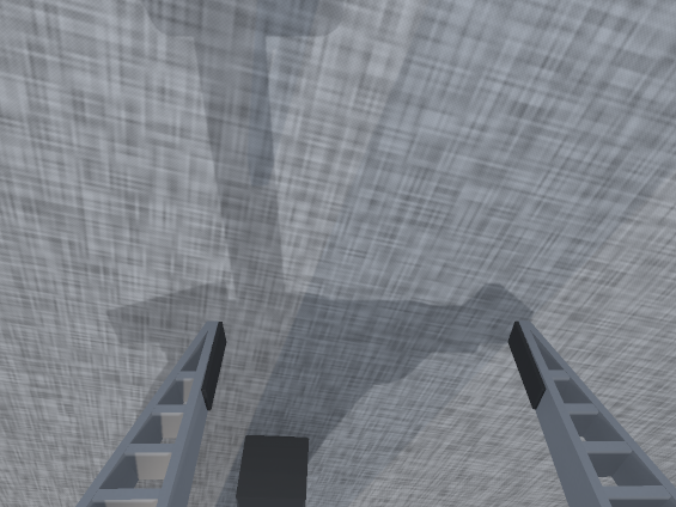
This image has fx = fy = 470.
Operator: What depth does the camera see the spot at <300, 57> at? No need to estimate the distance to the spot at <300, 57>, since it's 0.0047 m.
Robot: I think there's been a mix-up: it looks like 0.106 m, not 0.0047 m.
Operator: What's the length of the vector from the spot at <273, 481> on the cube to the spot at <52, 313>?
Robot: 0.108 m
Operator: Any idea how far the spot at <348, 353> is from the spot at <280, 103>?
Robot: 0.097 m
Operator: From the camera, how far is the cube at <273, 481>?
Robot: 0.196 m
